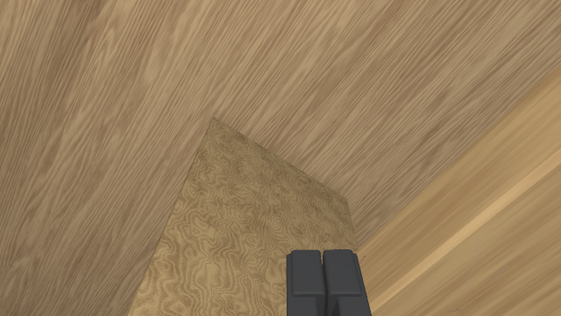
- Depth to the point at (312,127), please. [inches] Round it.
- 44 in or so.
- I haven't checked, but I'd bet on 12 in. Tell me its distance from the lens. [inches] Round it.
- Around 44 in.
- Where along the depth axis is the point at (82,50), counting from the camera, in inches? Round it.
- Somewhere near 40 in.
